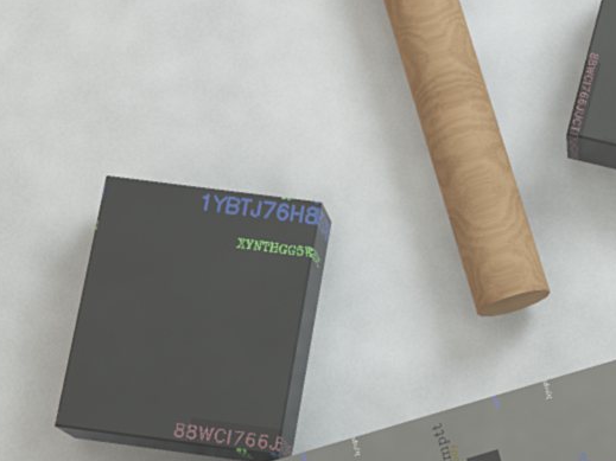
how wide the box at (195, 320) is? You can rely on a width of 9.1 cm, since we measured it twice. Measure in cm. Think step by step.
Real size = 9.1 cm (as stated)
No estimate is needed, so the answer is 9.1 cm.
